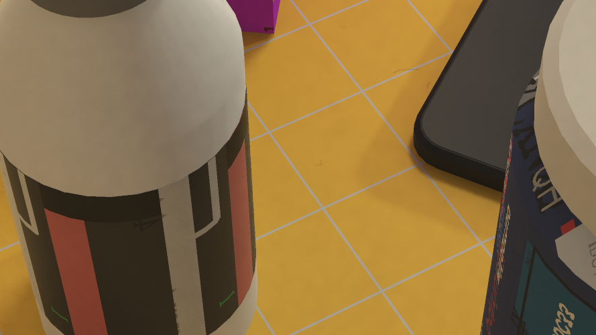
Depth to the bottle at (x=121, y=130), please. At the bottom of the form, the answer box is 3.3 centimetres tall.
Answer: 27.9 centimetres
